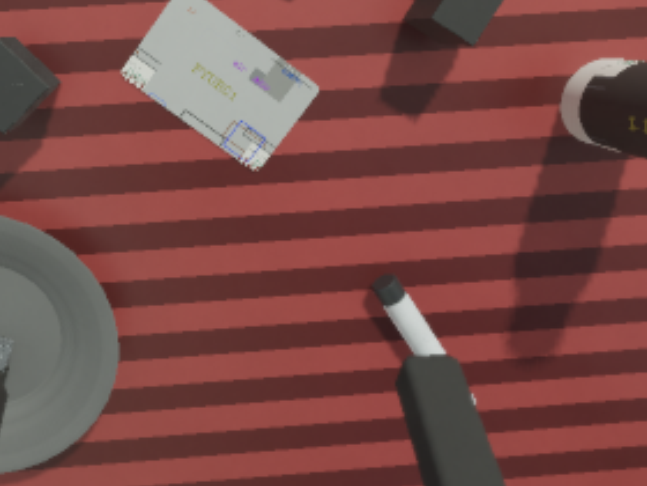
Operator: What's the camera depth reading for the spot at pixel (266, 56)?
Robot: approximately 29.5cm
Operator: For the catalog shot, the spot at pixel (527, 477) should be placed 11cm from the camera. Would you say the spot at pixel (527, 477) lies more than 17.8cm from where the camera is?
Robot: yes
